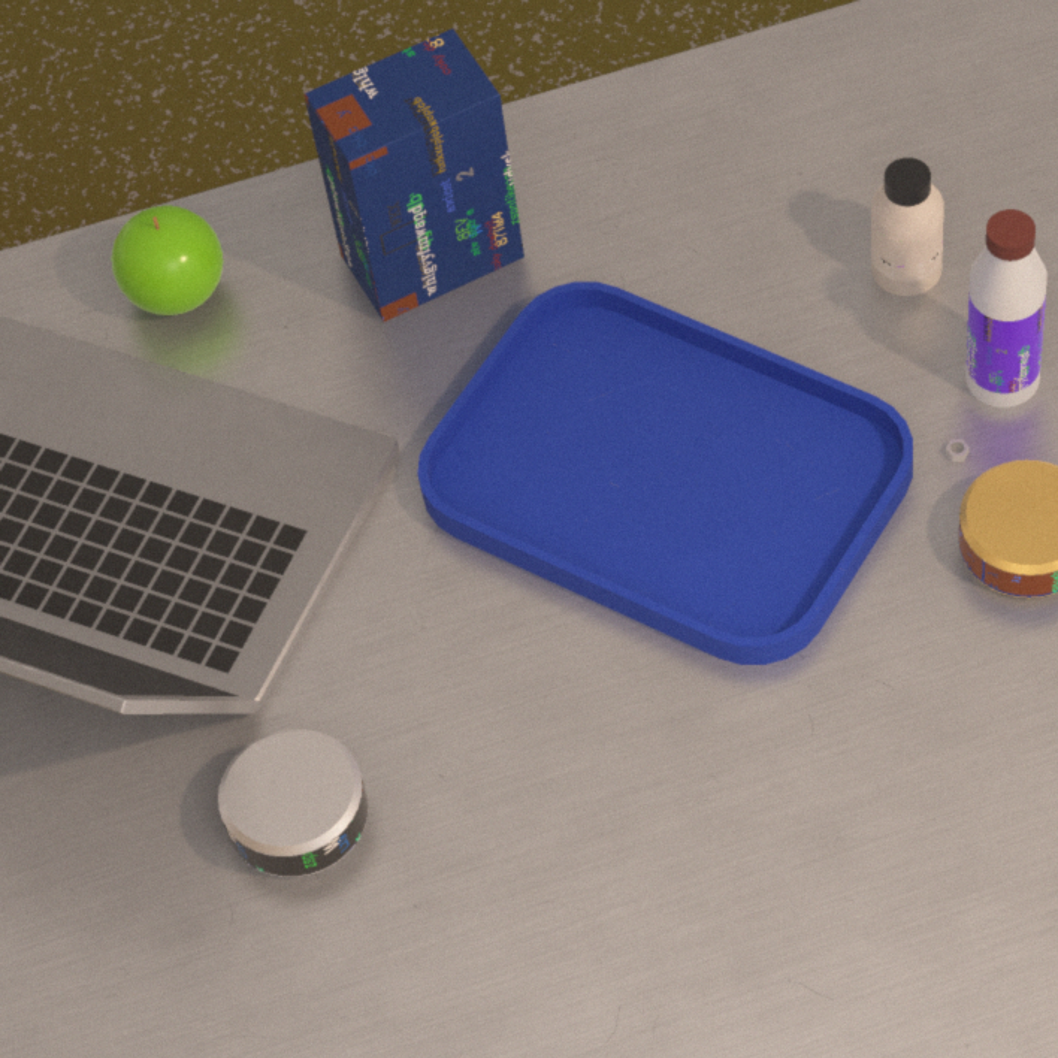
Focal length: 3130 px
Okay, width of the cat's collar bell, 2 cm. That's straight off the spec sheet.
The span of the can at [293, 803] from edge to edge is 8 cm.
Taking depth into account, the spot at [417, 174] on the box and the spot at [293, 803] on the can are 42 cm apart.
